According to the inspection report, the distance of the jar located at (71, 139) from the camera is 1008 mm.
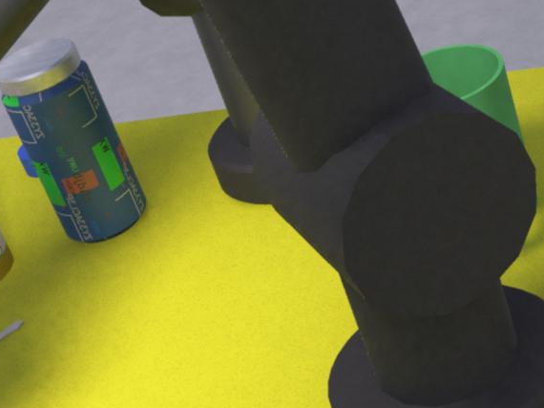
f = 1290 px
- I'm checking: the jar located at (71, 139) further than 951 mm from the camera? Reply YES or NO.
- YES
